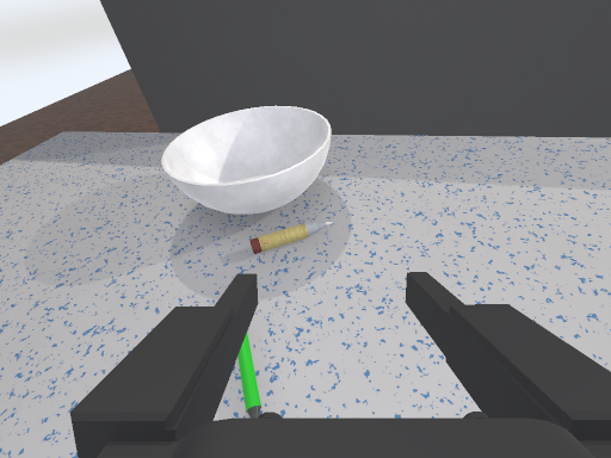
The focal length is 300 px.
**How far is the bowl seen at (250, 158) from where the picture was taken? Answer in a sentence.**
The bowl seen at (250, 158) is at a depth of 16.7 inches.

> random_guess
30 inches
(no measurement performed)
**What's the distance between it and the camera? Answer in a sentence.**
Seen from the camera, the bowl seen at (250, 158) lies at a depth of 16.7 inches.

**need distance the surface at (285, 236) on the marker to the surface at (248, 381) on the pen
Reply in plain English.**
Straight-line distance, the surface at (285, 236) on the marker to the surface at (248, 381) on the pen: 5.4 inches.

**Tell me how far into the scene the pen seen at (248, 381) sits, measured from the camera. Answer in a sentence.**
The camera sees the pen seen at (248, 381) at a depth of 8 inches.

